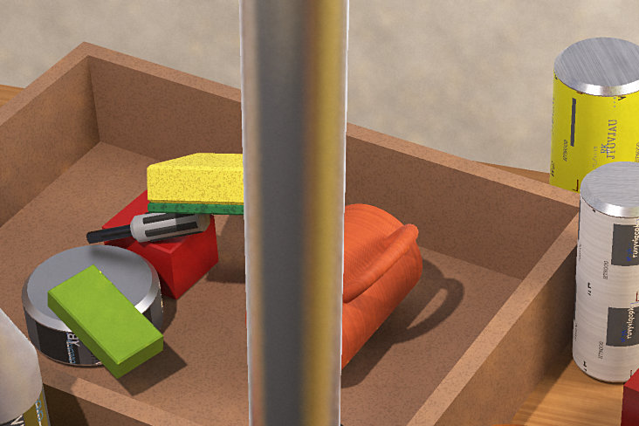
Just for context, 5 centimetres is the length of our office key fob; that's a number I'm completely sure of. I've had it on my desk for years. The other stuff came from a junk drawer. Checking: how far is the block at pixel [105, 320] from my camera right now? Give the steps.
True size ≈ 7.0 cm
Endpoints: (67, 280), (144, 362)
Apparent size = √((144 − 67)² + (362 − 280)²) = 112 px
Focal length ≈ 1980 px
Distance from the camera = focal length × true size ÷ apparent size = 1980 × 7.0 ÷ 112 = 123.8 cm
